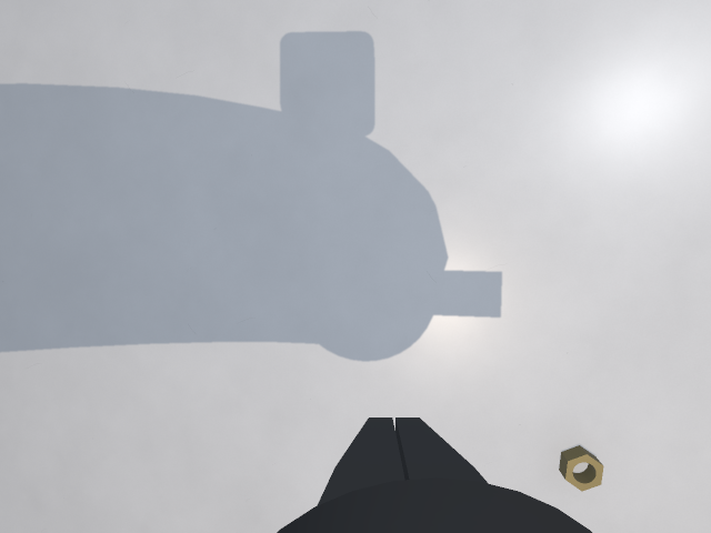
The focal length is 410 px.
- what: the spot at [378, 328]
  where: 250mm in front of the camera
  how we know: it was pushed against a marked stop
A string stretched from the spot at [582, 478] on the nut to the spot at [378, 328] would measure 146mm.
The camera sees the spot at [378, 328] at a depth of 250mm.
